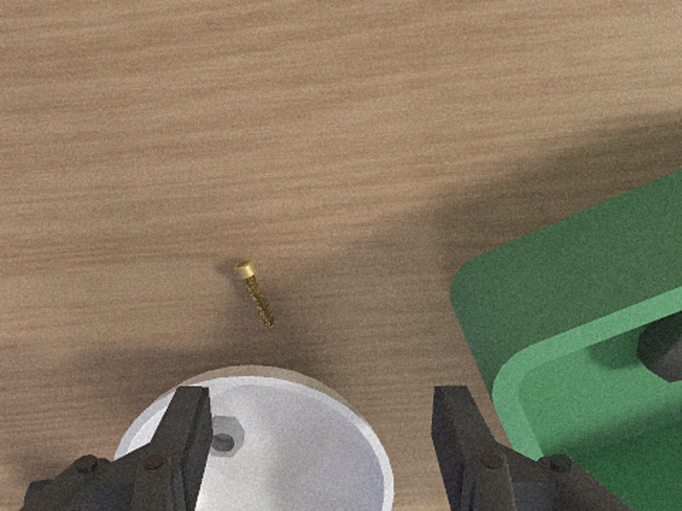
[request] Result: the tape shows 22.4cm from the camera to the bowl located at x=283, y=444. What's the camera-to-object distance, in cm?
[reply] 22.4cm
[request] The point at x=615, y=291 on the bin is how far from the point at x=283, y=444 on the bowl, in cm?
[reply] About 12.7cm
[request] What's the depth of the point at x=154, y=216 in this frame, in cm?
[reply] About 19.1cm
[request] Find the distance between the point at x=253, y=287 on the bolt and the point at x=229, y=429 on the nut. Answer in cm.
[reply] About 5.3cm
